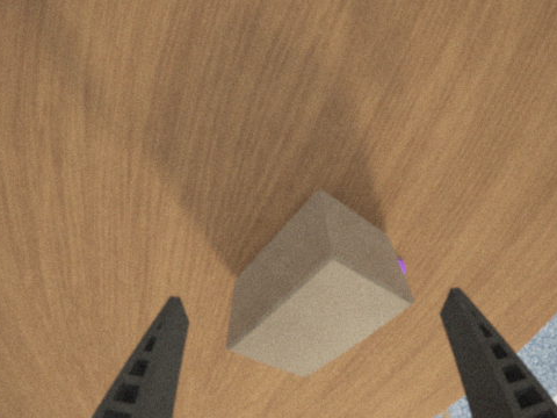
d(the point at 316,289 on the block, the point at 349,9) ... 3.9 inches
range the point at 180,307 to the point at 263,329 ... 1.3 inches
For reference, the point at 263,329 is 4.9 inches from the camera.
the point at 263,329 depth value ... 4.9 inches
